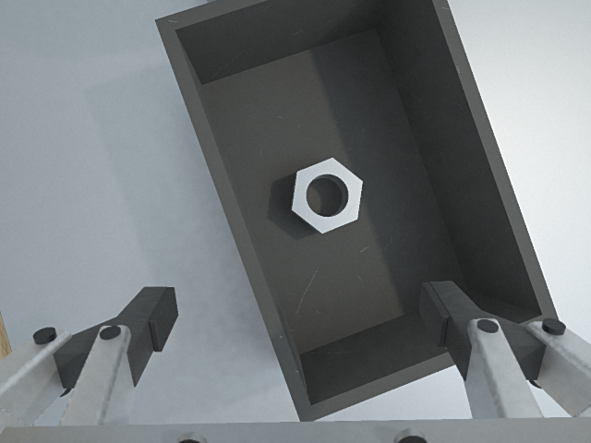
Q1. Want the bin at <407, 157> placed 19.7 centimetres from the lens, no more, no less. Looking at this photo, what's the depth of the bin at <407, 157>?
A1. 21 centimetres

